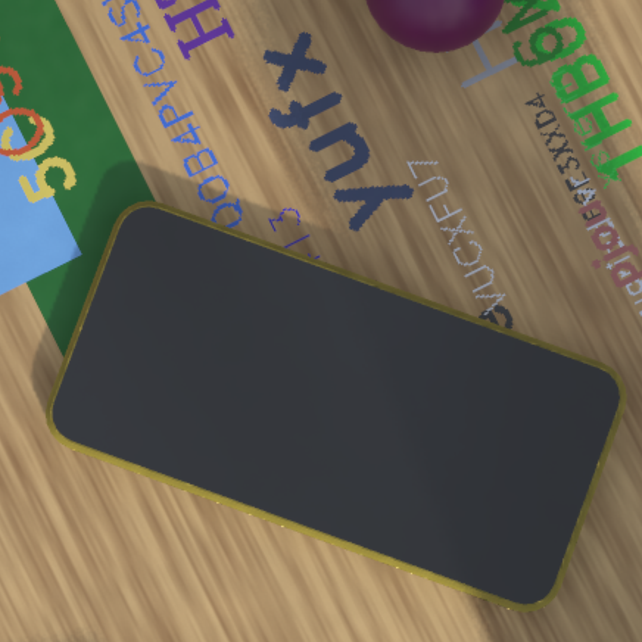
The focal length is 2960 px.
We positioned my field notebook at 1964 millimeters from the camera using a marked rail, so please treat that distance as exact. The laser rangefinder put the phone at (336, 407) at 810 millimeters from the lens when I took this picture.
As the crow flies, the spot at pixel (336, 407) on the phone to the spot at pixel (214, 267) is 51 millimeters.
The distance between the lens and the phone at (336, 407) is 810 millimeters.
